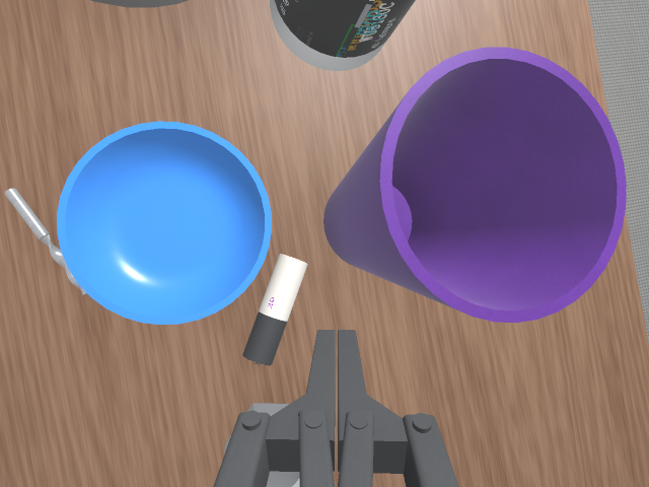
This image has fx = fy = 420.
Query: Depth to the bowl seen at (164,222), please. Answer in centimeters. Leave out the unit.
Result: 19
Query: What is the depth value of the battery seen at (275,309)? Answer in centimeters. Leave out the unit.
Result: 19
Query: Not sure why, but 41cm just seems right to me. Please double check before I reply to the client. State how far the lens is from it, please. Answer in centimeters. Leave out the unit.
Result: 19
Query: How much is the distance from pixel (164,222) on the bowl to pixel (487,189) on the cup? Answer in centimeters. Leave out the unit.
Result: 14
